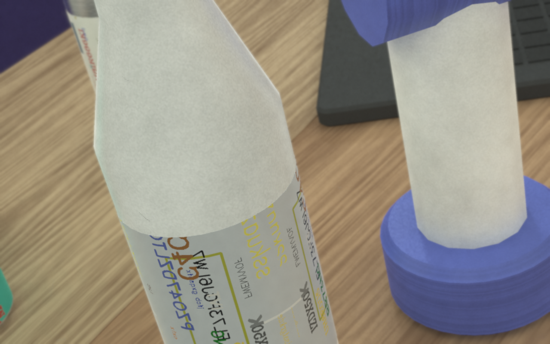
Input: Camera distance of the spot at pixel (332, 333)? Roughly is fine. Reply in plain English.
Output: The depth is 34 cm.
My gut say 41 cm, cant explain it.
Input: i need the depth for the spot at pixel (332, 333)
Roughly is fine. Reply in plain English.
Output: Roughly 34 cm.
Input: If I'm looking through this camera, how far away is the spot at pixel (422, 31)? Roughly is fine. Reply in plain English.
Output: It's 33 cm away.
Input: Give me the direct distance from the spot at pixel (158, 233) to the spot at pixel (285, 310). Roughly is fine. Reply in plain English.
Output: My estimate is 5 cm.
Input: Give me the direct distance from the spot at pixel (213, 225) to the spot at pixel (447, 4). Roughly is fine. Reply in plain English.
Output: That's roughly 11 cm.
